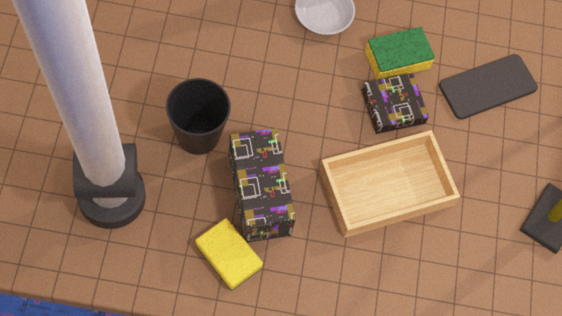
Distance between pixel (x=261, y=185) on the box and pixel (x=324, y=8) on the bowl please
0.37 m
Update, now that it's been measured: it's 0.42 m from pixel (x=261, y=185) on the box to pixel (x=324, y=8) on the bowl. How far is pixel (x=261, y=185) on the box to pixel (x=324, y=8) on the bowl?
0.42 m
